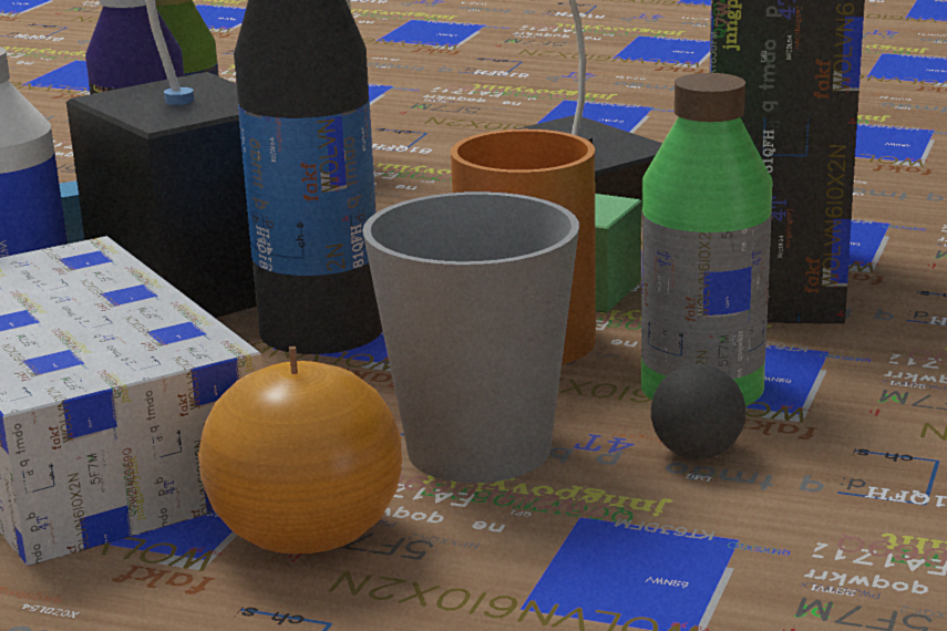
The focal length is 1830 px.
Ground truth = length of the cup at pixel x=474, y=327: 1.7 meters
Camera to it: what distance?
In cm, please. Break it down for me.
1.7 meters can't be right, so I'll go by the picture.
Physical size ≈ 12.3 cm
Opposite edges: (471, 193), (471, 482)
Size in the image = 482 − 193 = 289 px
Depth = focal length × physical size ÷ size in the image = 1830 × 12.3 ÷ 289 = 77.9 cm
